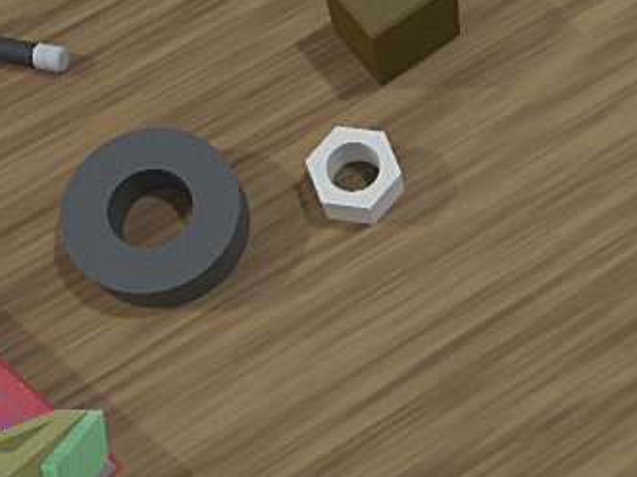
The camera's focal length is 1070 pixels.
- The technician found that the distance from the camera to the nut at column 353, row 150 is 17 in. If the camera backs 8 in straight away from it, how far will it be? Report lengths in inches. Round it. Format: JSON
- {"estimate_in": 25}
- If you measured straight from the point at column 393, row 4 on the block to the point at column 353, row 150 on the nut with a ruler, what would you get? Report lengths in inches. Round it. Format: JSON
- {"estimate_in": 2}
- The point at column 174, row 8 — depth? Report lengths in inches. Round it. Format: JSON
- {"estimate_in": 19}
